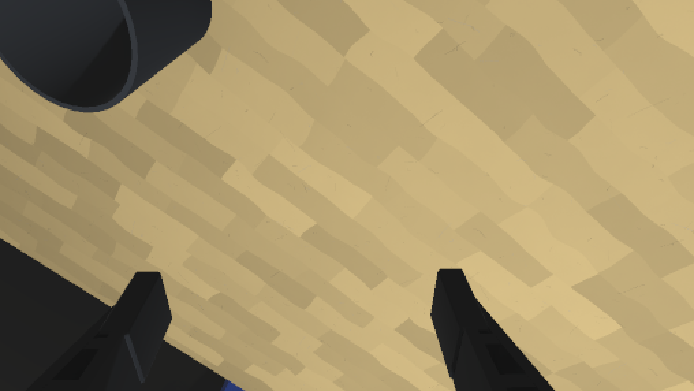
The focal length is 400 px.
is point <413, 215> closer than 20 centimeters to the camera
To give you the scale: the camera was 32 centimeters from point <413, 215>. No.
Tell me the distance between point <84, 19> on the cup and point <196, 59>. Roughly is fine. About 7 centimeters.
